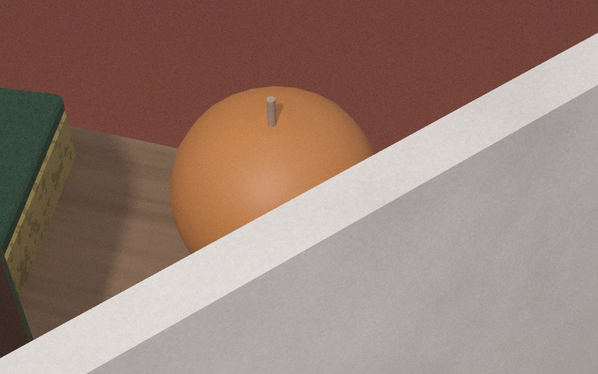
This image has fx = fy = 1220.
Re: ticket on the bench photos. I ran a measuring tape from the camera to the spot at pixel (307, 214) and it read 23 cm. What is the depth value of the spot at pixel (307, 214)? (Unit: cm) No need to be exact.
It's 23 cm.
